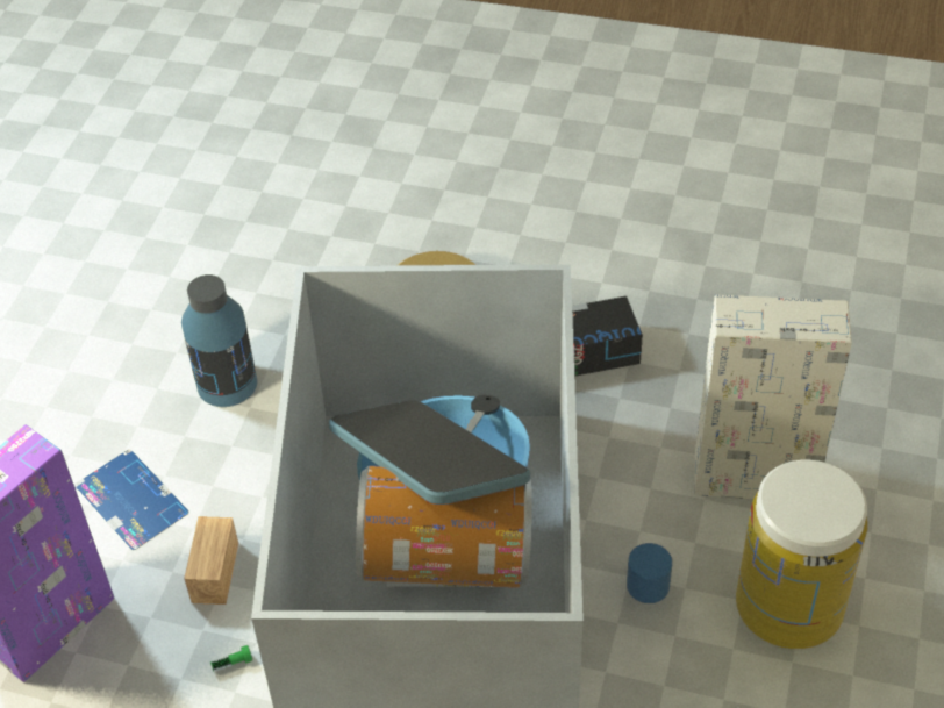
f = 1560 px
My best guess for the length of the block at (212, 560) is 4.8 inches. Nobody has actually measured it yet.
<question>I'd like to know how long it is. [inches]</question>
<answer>2.5 inches.</answer>
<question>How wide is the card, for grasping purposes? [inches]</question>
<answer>2.1 inches.</answer>
